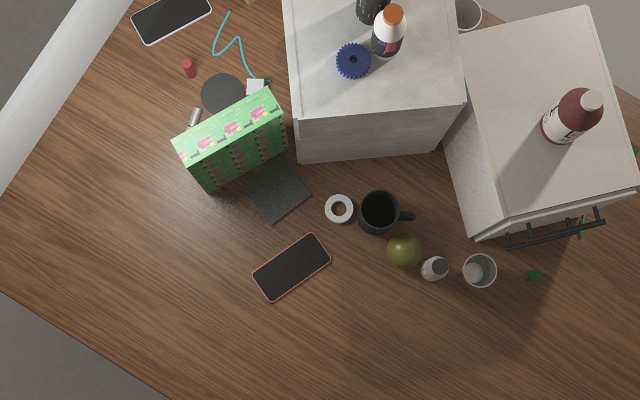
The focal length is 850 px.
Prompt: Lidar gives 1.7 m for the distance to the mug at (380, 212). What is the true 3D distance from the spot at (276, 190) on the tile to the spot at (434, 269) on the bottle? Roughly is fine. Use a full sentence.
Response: From the spot at (276, 190) on the tile to the spot at (434, 269) on the bottle it is 0.4 m.

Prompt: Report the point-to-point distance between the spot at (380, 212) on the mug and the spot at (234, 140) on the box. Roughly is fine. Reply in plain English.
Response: Straight-line distance, the spot at (380, 212) on the mug to the spot at (234, 140) on the box: 0.4 m.

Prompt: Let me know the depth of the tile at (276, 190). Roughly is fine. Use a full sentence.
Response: Along the camera's viewing axis, the tile at (276, 190) is 1.7 m out.

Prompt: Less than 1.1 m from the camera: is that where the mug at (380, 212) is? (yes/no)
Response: No.

